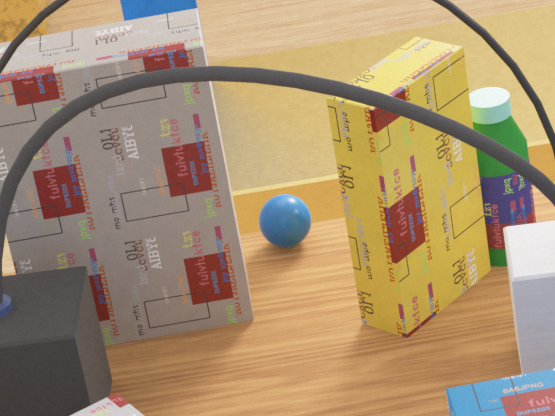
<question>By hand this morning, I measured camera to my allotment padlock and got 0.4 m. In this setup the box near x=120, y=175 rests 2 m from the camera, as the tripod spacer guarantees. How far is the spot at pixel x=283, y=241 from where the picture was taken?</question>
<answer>2.17 m.</answer>
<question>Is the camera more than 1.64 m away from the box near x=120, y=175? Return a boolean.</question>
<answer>True</answer>
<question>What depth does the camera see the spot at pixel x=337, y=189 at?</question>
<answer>3.78 m.</answer>
